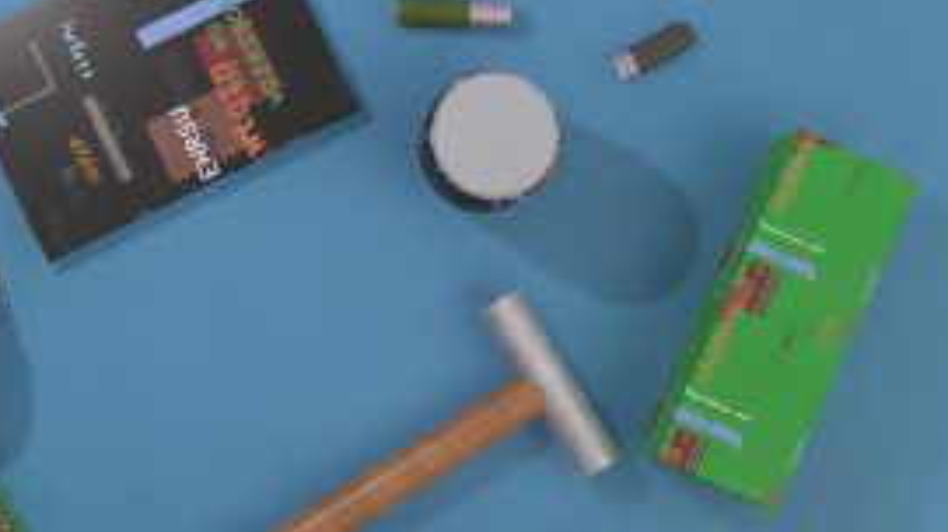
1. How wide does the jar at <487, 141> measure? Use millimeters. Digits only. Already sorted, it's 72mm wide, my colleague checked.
72
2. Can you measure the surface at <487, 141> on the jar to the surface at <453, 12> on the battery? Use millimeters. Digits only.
112
